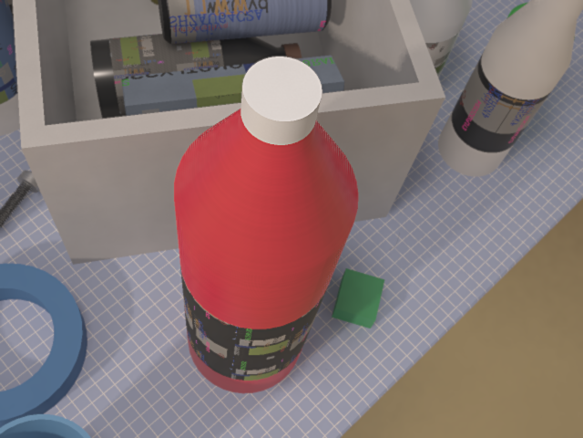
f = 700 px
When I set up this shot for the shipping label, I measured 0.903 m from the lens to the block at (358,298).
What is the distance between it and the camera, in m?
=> 0.903 m
